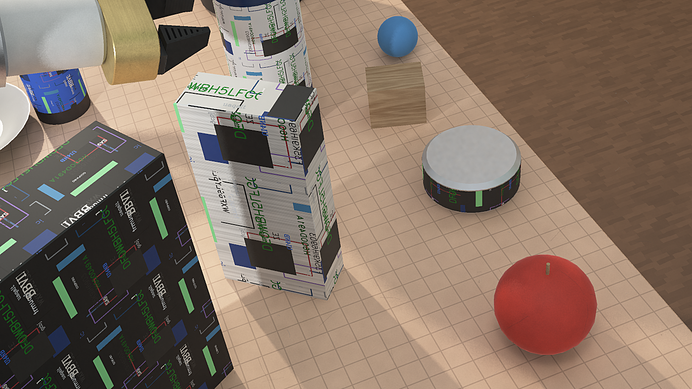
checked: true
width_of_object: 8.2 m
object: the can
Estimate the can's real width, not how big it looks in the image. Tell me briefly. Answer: About 8.2 centimeters, going by the photo. Is 8.2 m a typo?
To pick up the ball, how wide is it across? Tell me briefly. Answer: Somewhere near 4.2 centimeters.
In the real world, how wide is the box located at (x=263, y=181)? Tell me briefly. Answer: I'd say 9.9 centimeters.
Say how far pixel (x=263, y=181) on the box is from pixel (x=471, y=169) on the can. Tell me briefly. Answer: It comes to 20.2 centimeters.
